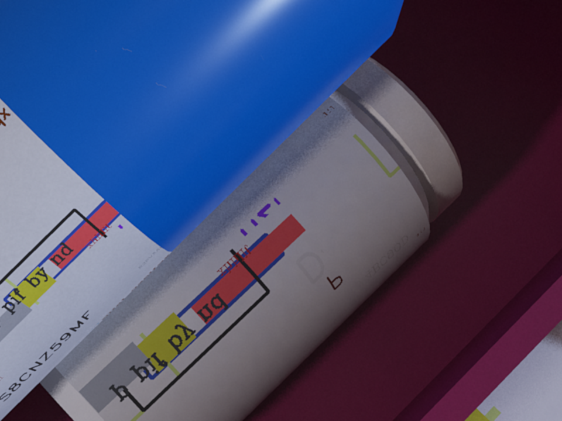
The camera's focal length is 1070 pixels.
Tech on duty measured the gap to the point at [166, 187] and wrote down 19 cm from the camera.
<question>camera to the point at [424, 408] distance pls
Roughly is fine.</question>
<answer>roughly 21 cm</answer>
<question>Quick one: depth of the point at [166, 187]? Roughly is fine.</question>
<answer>19 cm</answer>
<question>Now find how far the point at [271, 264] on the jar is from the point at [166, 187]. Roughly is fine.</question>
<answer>roughly 5 cm</answer>
